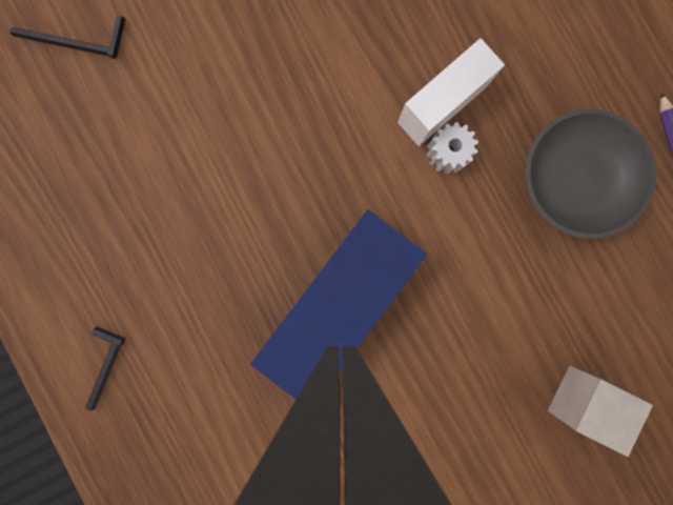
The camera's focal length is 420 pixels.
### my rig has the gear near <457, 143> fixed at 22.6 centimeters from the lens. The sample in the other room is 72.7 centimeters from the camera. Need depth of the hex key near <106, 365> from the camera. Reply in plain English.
That's 22.9 centimeters.

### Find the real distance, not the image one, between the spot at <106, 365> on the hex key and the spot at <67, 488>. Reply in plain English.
95.9 centimeters

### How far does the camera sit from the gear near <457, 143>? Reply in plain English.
22.6 centimeters.

